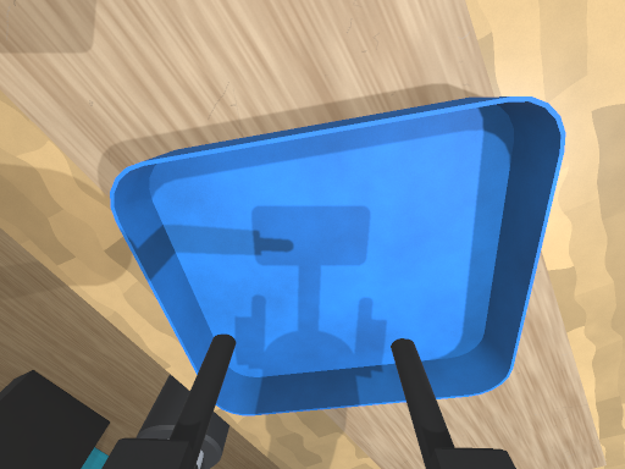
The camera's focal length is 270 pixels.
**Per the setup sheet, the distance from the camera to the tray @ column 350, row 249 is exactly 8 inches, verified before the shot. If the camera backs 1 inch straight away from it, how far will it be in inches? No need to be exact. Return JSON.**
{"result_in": 9}

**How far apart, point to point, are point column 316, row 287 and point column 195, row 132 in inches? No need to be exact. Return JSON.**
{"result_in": 6}

